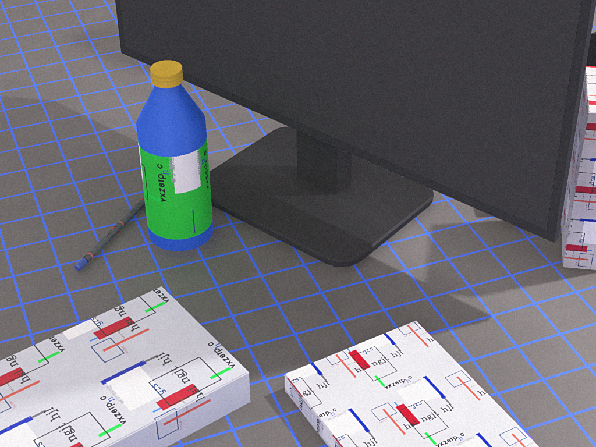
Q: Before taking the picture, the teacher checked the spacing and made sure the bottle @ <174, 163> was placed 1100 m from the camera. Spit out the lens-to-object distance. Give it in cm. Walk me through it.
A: 1100 m can't be right, so I'll go by the picture.
True size ≈ 6.5 cm
Opposite edges: (140, 159), (207, 152)
Size in pixels = √((207 - 140)² + (159 - 152)²) = 67 px
Focal length ≈ 1140 px
Depth = focal length · true size / size in pixels = 1140 · 6.5 / 67 = 110.6 cm
